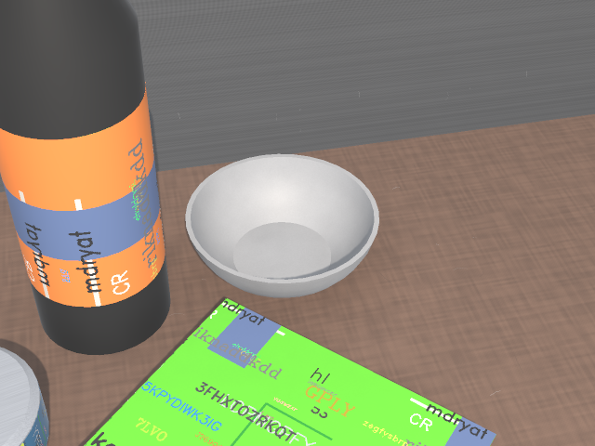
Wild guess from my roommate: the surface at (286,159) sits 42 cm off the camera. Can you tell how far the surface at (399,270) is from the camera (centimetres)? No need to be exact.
55 cm
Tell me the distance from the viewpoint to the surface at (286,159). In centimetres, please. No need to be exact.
57 cm
